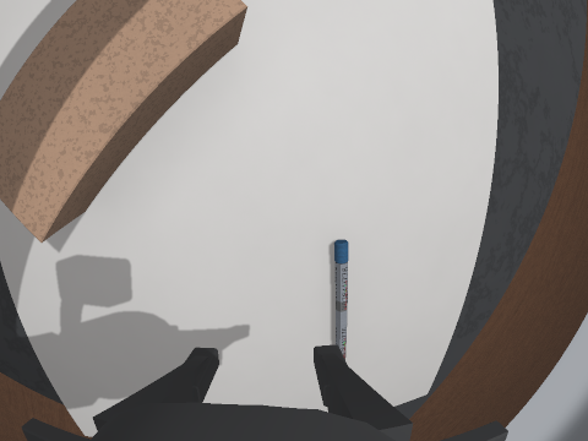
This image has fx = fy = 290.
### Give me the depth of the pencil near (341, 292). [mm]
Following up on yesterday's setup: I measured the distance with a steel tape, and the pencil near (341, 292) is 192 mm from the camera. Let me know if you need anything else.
192 mm

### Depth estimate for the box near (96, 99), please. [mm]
86 mm

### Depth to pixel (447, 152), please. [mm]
193 mm

